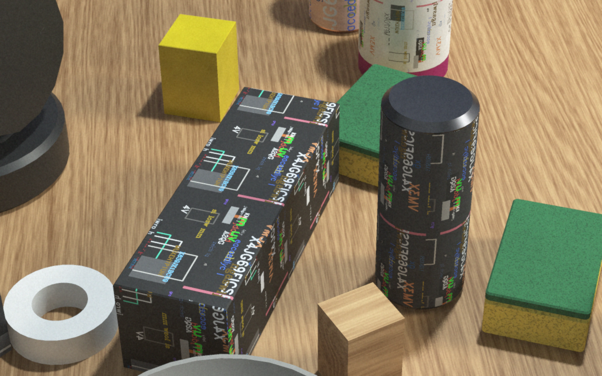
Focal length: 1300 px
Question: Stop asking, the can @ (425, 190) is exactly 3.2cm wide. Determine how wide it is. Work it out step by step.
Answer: Real size = 3.2 cm, as given
Answer: 3.2 cm
